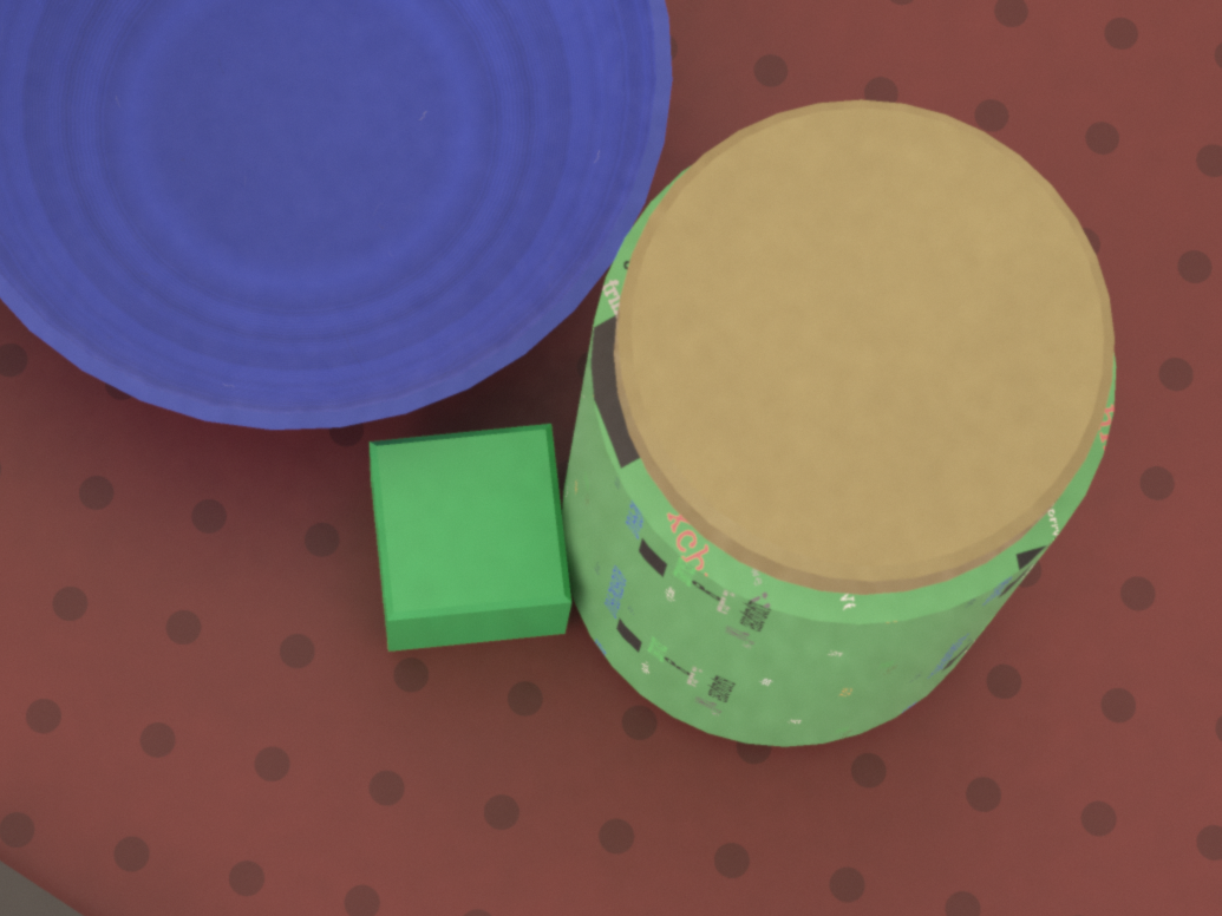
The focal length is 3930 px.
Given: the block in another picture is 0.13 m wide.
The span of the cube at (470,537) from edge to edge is 0.03 m.
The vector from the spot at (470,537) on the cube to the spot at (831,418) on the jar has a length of 0.13 m.
